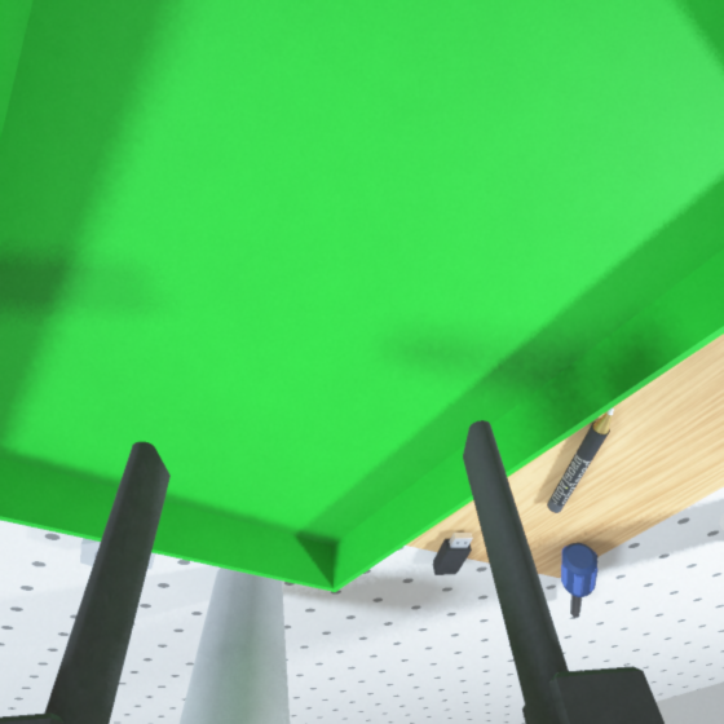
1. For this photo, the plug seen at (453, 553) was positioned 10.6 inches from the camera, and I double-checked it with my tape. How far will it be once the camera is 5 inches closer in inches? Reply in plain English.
It works out to 5.6 inches.
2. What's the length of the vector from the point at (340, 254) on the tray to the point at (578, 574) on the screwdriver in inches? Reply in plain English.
Going straight from the point at (340, 254) on the tray to the point at (578, 574) on the screwdriver covers 9.4 inches.
